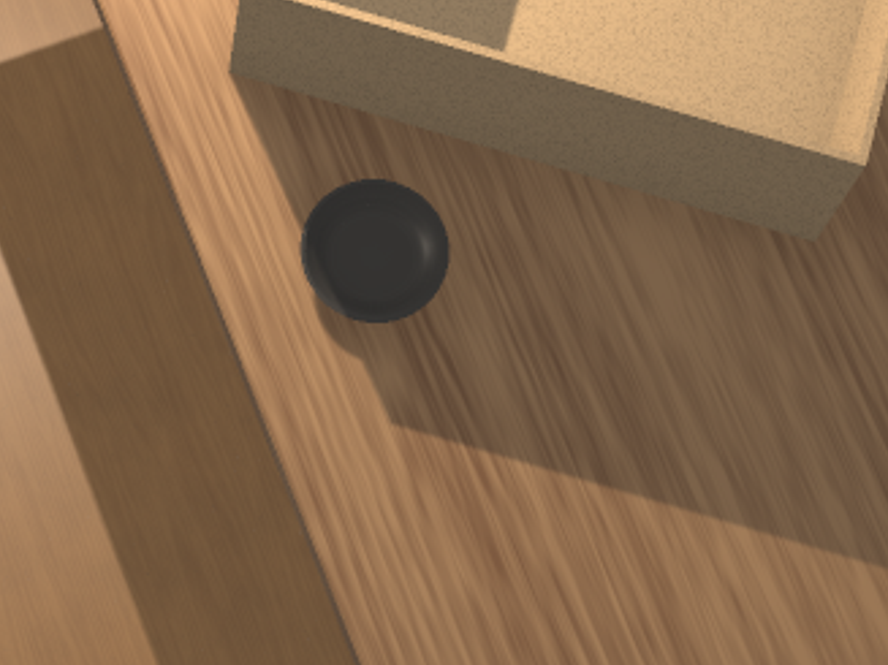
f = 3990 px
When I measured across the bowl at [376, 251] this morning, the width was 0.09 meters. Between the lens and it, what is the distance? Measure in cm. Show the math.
True size = 9.0 cm (given)
Opposite edges: (302, 251), (449, 251)
Size in the image = 449 - 302 = 147 px
Distance from the camera = focal length · true size / size in the image = 3990 · 9.0 / 147 = 244.3 cm
